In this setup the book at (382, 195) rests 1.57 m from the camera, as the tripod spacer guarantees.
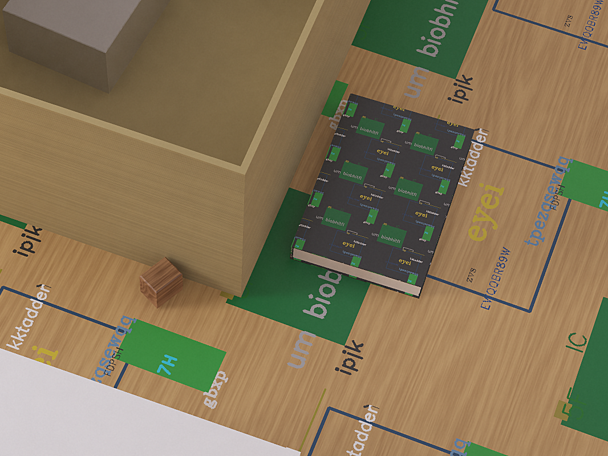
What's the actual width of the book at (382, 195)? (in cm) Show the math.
Depth ≈ 157.0 cm (given)
Edges: (319, 172), (447, 216)
Span in the image = sqrt((447 - 319)^2 + (216 - 172)^2) = 135 px
Focal length ≈ 1730 px
True span = depth * span in the image / focal length = 157.0 * 135 / 1730 = 12.3 cm
